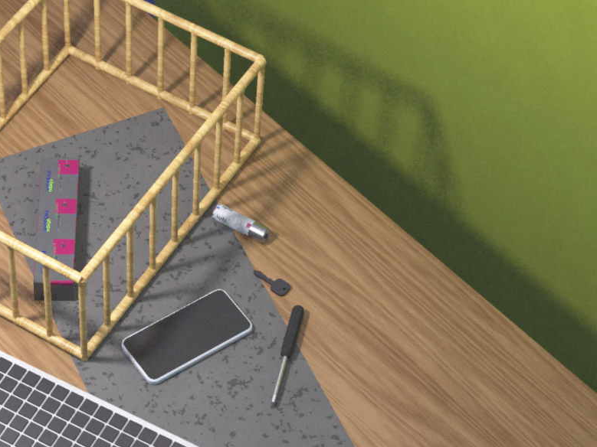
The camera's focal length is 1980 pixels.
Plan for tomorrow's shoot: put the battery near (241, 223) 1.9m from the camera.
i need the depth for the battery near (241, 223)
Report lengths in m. 2.39
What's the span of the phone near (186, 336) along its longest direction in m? 0.14
